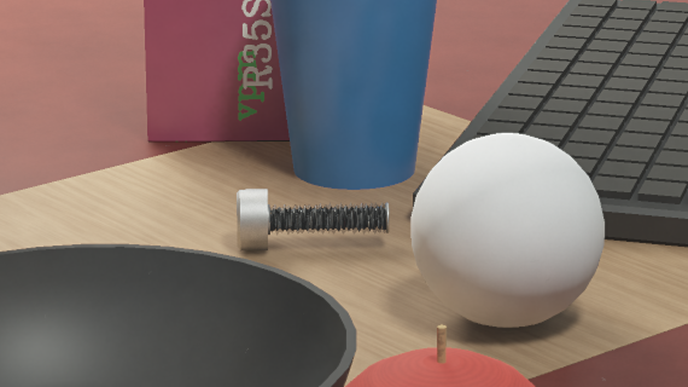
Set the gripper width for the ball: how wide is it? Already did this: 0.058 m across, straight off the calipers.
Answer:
It's 0.058 m, as stated.
